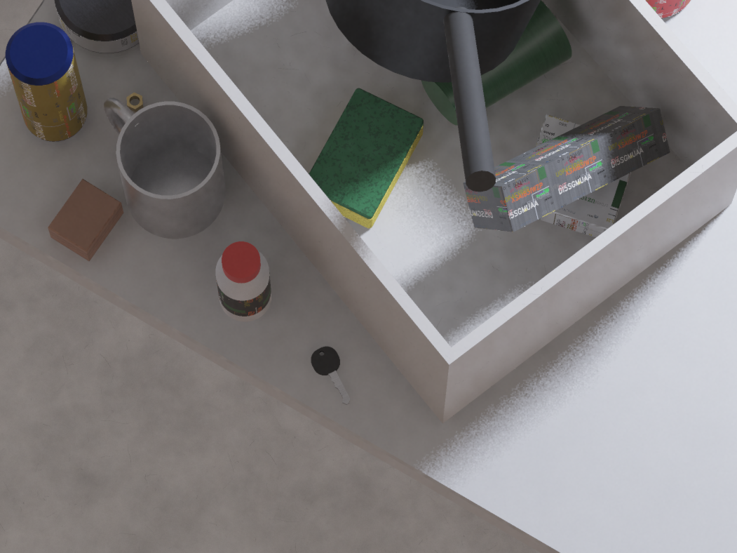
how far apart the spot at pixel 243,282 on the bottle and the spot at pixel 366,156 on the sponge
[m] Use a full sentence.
From the spot at pixel 243,282 on the bottle to the spot at pixel 366,156 on the sponge it is 0.16 meters.
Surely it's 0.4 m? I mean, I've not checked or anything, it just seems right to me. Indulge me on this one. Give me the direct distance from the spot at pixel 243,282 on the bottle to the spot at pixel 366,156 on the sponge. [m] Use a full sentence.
Measured in 3D, the distance from the spot at pixel 243,282 on the bottle to the spot at pixel 366,156 on the sponge is 0.16 meters.
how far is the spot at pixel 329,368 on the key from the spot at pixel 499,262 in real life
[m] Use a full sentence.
The vector from the spot at pixel 329,368 on the key to the spot at pixel 499,262 has a length of 0.16 meters.
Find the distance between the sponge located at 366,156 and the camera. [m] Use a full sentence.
The camera sees the sponge located at 366,156 at a depth of 2.36 meters.
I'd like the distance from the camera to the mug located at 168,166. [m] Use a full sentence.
Seen from the camera, the mug located at 168,166 lies at a depth of 2.39 meters.
